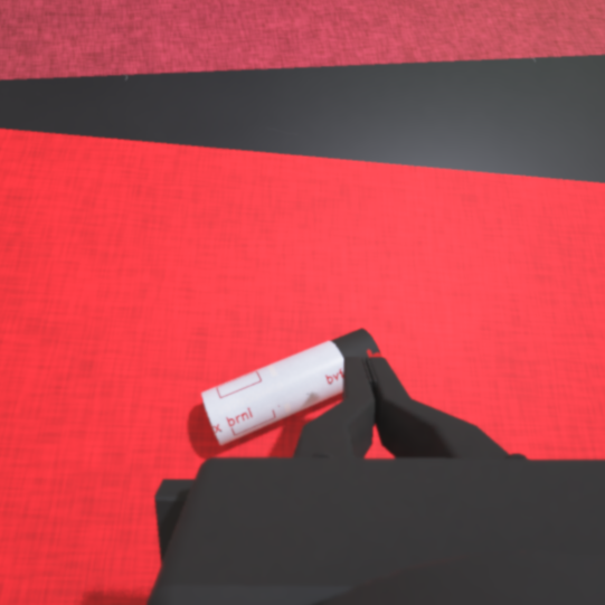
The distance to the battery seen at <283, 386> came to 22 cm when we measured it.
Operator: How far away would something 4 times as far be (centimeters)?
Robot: 88 cm
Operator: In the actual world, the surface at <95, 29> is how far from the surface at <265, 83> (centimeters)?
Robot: 167.8 cm
